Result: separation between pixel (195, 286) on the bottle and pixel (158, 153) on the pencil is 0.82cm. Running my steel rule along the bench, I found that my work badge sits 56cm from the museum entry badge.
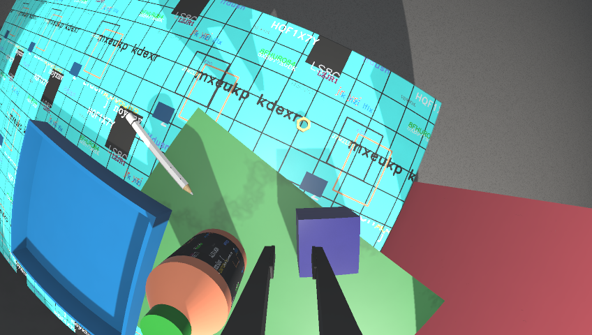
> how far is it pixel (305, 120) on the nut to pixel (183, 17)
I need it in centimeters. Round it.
19cm
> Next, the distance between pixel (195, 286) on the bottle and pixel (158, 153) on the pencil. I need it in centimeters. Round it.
It looks closer to 15cm, so I'd double-check that 0.82cm.
